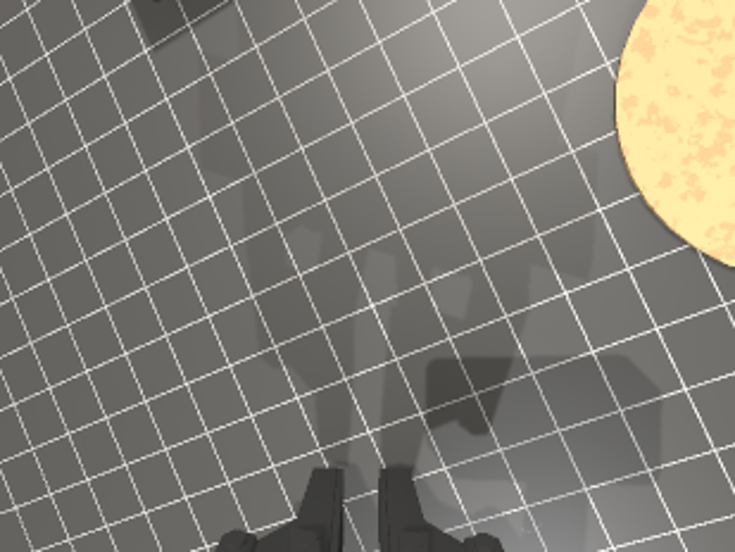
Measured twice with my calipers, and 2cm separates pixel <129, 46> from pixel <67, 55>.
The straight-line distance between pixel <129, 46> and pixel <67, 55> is 2cm.
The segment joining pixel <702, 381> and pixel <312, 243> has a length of 9cm.
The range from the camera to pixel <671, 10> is 12cm.
